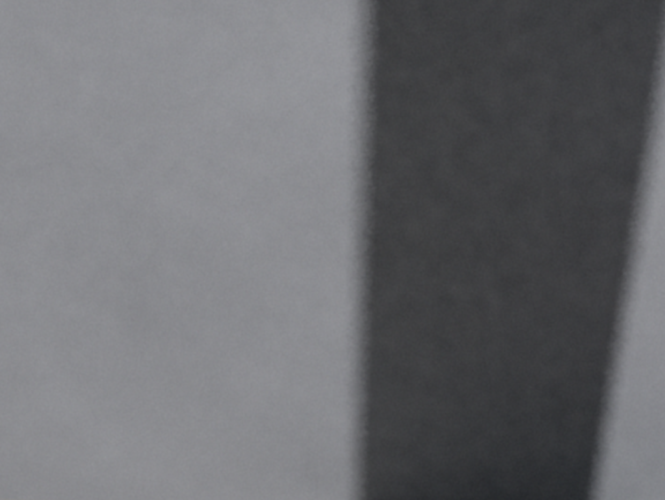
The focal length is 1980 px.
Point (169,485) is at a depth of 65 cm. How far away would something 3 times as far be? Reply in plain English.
That would be 195 cm.
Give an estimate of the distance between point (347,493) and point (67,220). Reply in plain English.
As the crow flies, point (347,493) to point (67,220) is 14.5 cm.
